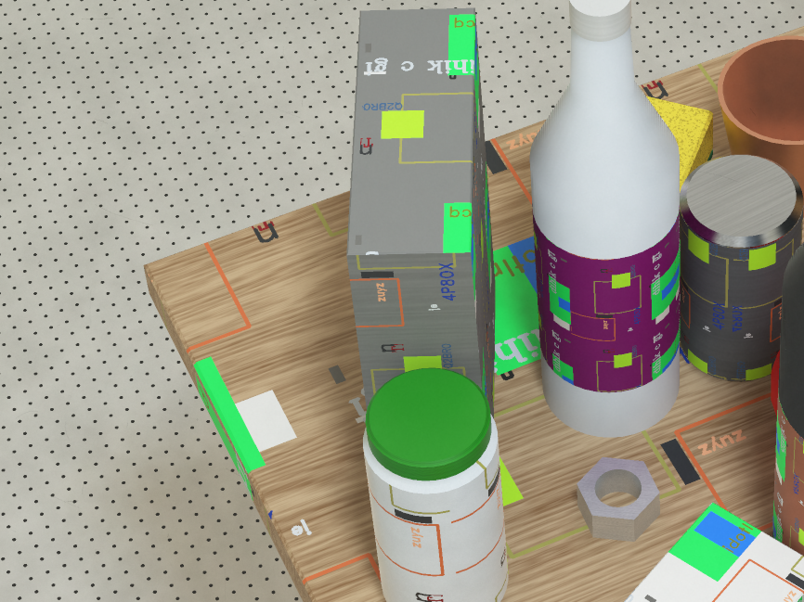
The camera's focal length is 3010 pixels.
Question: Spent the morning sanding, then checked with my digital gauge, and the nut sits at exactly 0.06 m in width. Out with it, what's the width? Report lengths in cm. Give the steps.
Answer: Actual size = 6.0 cm (your figure)
No estimate is needed, so the answer is 6.0 cm.
